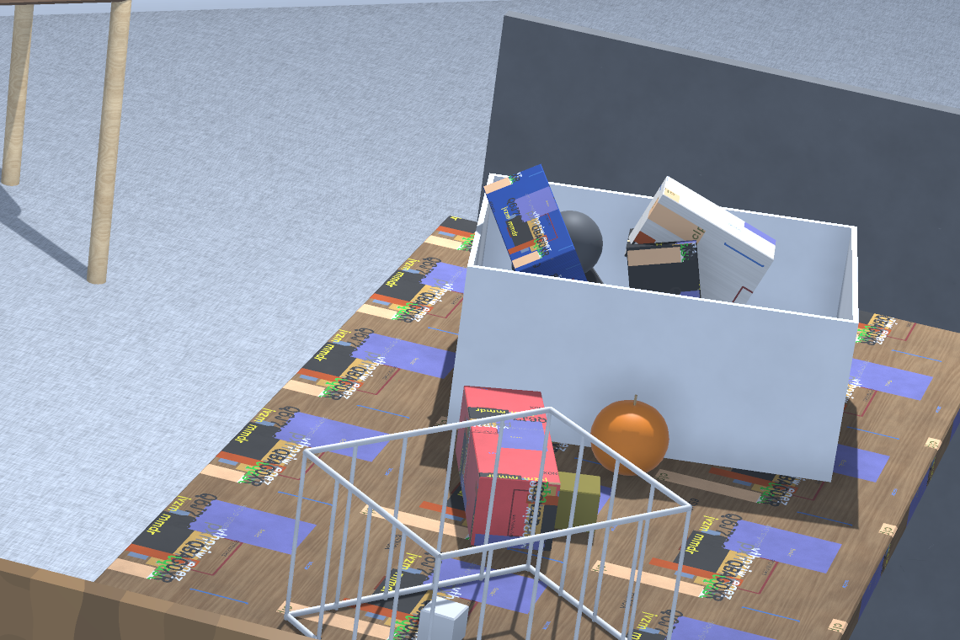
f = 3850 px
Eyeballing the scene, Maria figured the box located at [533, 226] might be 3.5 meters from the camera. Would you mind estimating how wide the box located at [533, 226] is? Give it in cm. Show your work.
Distance ≈ 374.4 cm
Opposite edges: (505, 245), (563, 222)
Size in pixels = √((563 - 505)² + (245 - 222)²) = 62 px
Real size = distance · size in pixels / focal length = 374.4 · 62 / 3850 = 6.0 cm
